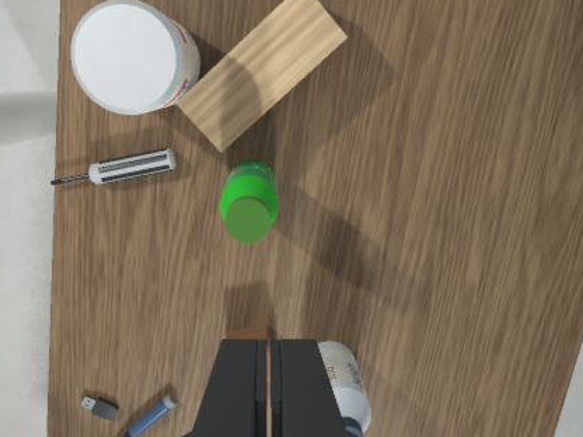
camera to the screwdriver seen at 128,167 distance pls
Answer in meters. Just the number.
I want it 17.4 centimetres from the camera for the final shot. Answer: 0.456
